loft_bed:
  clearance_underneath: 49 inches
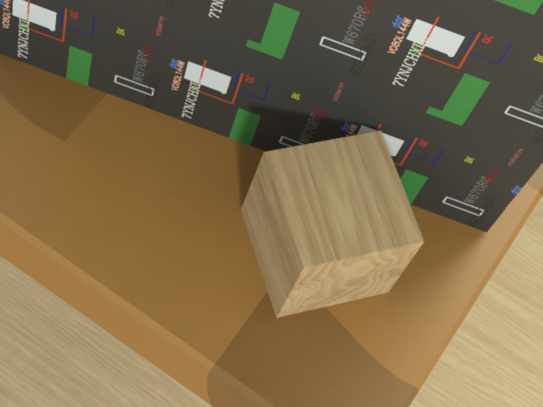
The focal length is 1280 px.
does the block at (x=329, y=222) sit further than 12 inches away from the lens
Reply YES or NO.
YES
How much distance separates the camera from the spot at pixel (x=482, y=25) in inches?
14.1 inches
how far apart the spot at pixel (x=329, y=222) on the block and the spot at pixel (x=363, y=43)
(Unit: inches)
2.2 inches
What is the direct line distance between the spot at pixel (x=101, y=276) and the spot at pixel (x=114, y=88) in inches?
2.7 inches
